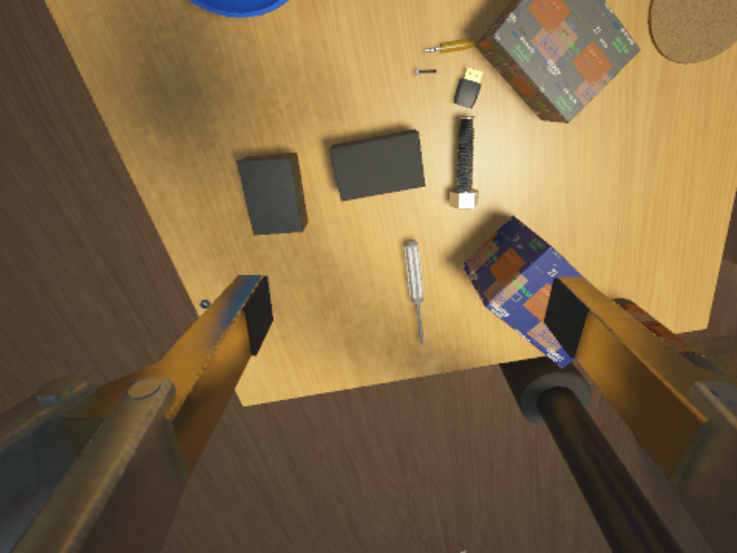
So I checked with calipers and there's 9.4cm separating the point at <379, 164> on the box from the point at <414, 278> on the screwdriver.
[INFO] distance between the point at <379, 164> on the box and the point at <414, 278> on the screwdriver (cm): 9.4
